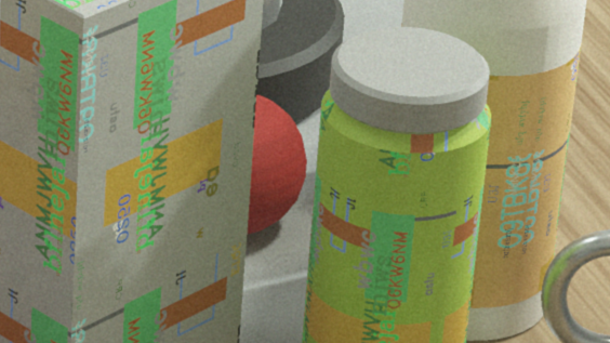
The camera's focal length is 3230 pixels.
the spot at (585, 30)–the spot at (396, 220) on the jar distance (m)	0.377
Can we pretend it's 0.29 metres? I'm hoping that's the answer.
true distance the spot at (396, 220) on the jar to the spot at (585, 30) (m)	0.377
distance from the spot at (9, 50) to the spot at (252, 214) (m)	0.197
